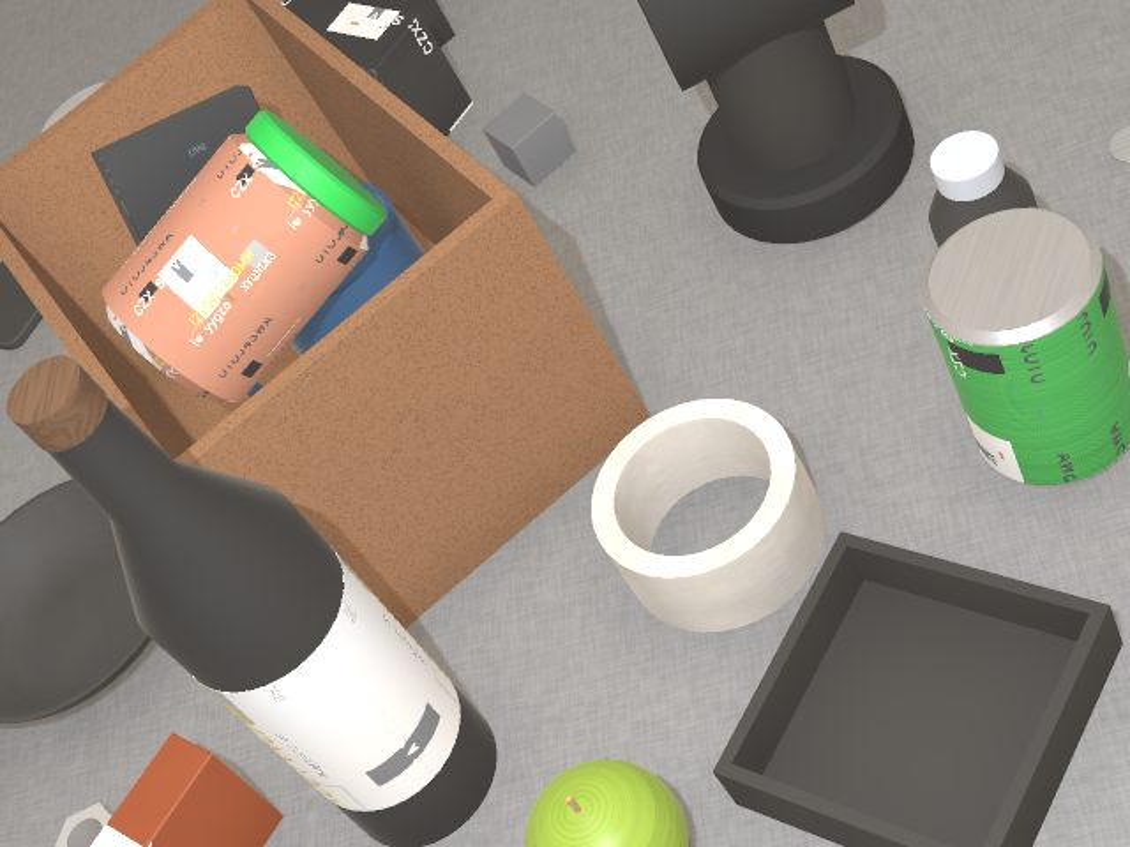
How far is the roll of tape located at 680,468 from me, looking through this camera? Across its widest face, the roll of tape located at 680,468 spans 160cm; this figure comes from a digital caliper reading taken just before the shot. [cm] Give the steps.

160cm can't be right, so I'll go by the picture.
True size ≈ 9.5 cm
Endpoints: (614, 563), (804, 468)
Apparent size = √((804 - 614)² + (563 - 468)²) = 212 px
Focal length ≈ 1800 px
Distance = focal length × true size / apparent size = 1800 × 9.5 / 212 = 80.7 cm
